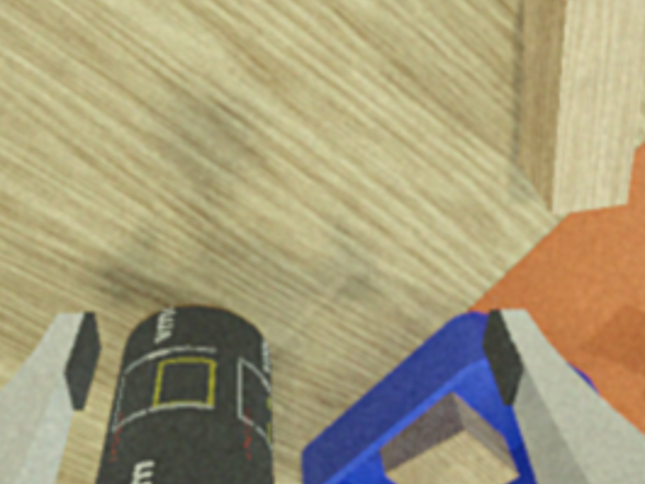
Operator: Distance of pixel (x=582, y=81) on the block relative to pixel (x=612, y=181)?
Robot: They're about 4.6 cm apart.
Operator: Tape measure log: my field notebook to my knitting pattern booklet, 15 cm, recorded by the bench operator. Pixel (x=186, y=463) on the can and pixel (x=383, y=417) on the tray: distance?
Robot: ~13 cm
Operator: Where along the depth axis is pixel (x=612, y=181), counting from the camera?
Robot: 26.3 cm, roughly.
